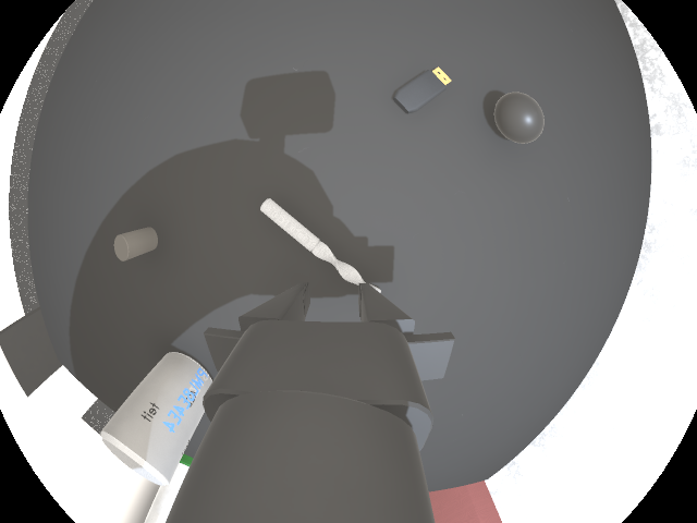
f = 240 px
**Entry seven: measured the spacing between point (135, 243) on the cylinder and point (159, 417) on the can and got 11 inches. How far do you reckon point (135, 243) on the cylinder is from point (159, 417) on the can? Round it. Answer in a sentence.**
I get 11 inches.

